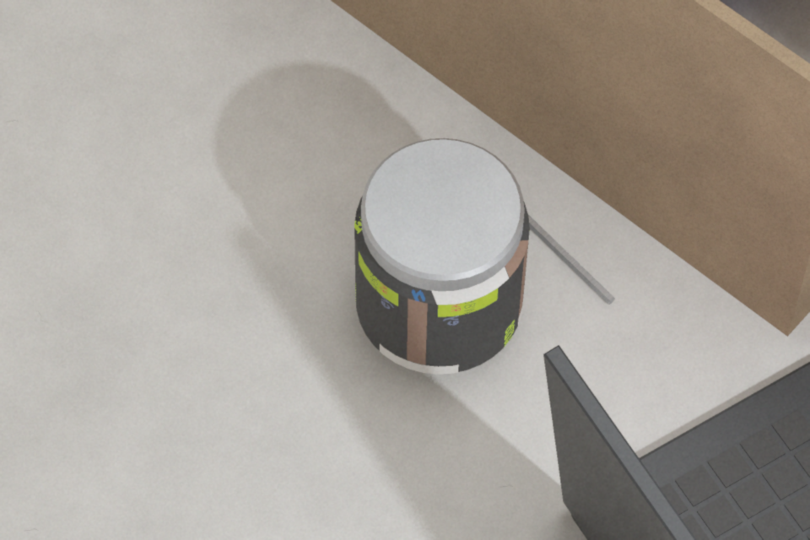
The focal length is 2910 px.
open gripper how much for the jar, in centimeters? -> 8 cm
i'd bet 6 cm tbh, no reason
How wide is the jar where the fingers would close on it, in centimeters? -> 8 cm
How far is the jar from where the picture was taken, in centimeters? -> 137 cm
